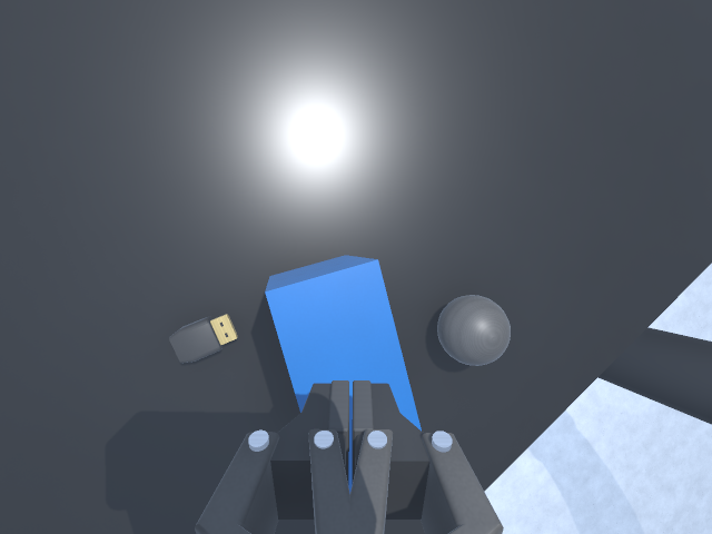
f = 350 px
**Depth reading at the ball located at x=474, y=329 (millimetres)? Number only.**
181

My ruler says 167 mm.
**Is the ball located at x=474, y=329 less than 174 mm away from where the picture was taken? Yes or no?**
yes

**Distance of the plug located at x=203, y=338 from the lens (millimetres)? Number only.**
164

